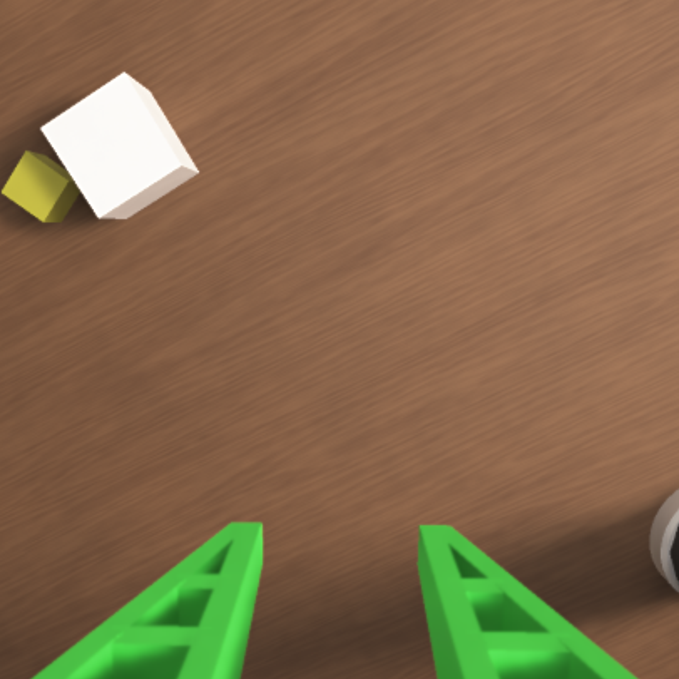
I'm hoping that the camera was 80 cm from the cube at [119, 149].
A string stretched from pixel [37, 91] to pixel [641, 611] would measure 53.1 cm.
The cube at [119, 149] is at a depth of 38.7 cm.
